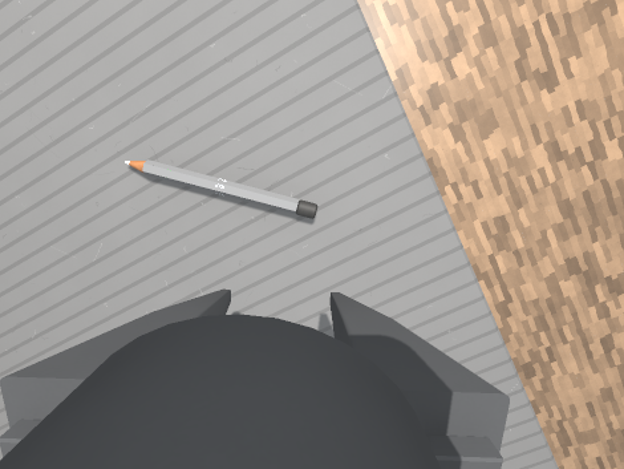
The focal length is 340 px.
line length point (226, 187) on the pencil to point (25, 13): 13.5 cm.
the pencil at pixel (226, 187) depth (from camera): 18 cm.
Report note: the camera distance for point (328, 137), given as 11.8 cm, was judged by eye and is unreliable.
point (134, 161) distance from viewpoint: 18 cm.
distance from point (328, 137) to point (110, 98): 11.8 cm.
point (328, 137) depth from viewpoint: 18.4 cm.
